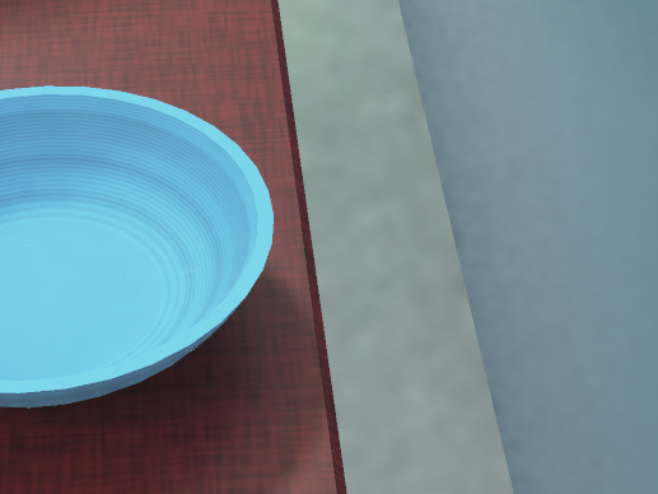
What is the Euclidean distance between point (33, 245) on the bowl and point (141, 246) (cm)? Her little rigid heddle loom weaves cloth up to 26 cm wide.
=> 2 cm
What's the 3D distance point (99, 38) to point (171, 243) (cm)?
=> 9 cm
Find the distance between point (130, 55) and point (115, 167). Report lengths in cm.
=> 6 cm
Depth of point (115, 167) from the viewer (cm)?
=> 38 cm
